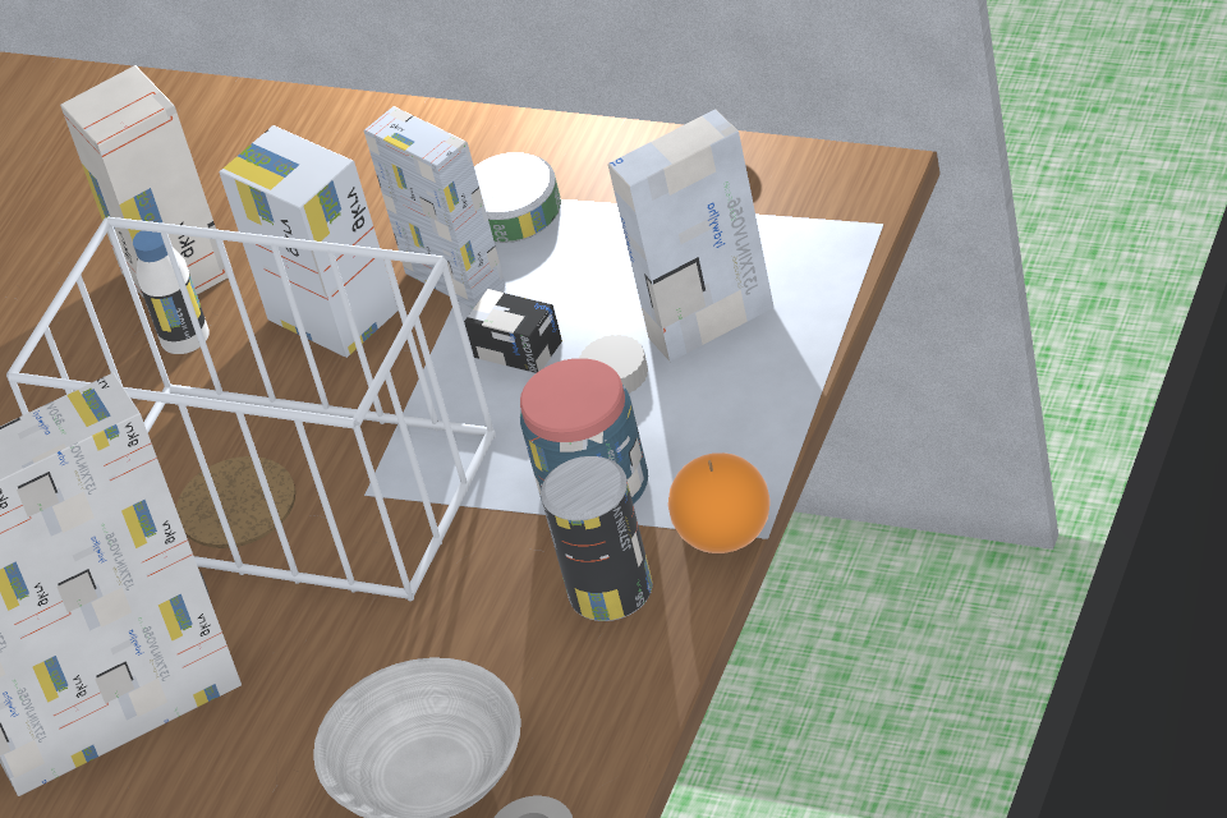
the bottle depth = 312 centimeters
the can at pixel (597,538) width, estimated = 6 centimeters
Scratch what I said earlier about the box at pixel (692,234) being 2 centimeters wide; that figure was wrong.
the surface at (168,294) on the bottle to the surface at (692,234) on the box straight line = 46 centimeters
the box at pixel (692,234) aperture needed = 11 centimeters
